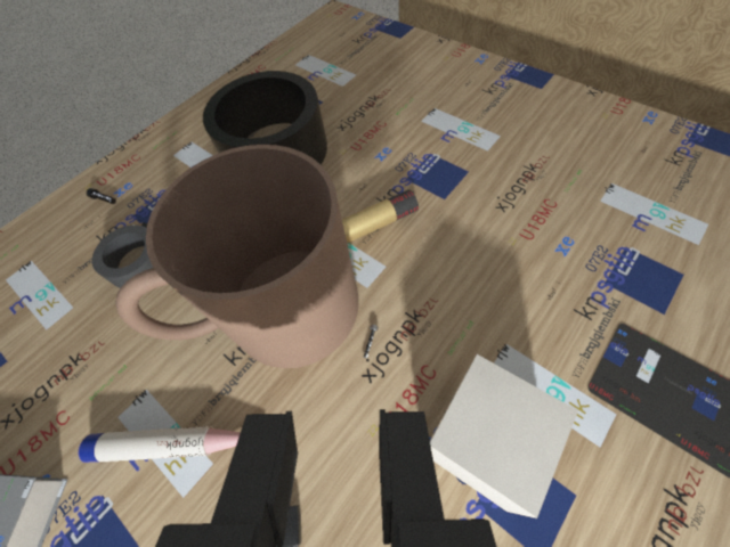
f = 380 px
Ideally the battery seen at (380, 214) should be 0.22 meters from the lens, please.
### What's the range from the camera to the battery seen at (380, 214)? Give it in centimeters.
28.3 cm

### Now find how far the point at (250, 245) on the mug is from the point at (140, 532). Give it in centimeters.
17.7 cm

